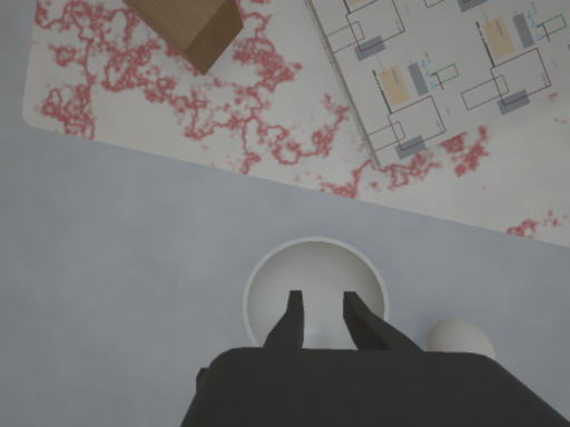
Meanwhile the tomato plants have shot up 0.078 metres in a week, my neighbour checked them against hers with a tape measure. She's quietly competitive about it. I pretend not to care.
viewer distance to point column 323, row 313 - 0.198 metres
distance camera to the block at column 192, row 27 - 0.158 metres
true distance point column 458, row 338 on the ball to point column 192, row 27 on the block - 0.258 metres
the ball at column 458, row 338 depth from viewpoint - 0.166 metres
